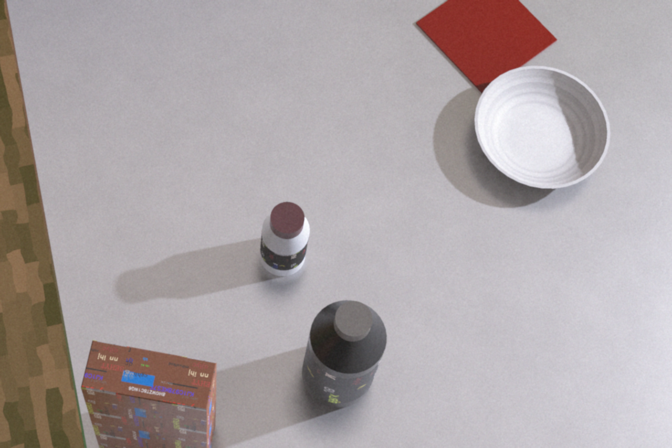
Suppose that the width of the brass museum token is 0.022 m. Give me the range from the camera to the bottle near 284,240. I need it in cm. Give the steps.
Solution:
Physical size ≈ 4.1 cm
Opposite edges: (261, 236), (307, 241)
Size in the image = √((307 - 261)² + (241 - 236)²) = 46 px
Focal length ≈ 1360 px
Distance = focal length · physical size / size in the image = 1360 · 4.1 / 46 = 121.2 cm
